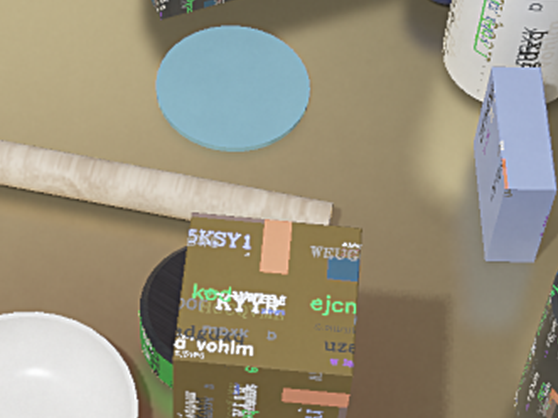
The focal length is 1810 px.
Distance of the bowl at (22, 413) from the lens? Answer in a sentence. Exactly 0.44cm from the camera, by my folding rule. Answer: That 0.44cm doesn't fit this picture. I'd estimate 94.6cm.
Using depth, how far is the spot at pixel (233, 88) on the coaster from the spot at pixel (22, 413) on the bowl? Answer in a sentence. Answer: My estimate is 24.4cm.
